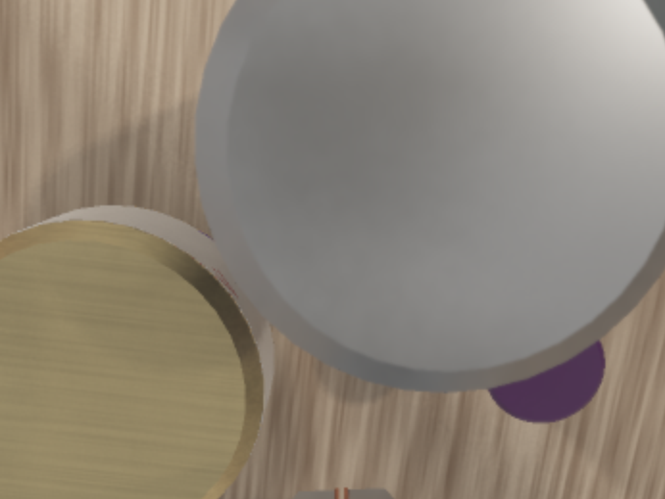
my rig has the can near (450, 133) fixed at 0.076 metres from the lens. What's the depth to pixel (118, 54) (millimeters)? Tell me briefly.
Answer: Relative to the camera, pixel (118, 54) sits at a depth of 206 mm.
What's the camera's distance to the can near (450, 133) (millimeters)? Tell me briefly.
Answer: The range from the camera to the can near (450, 133) is 76 mm.
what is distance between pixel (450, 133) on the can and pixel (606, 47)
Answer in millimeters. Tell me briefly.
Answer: The distance from pixel (450, 133) on the can to pixel (606, 47) is 17 mm.
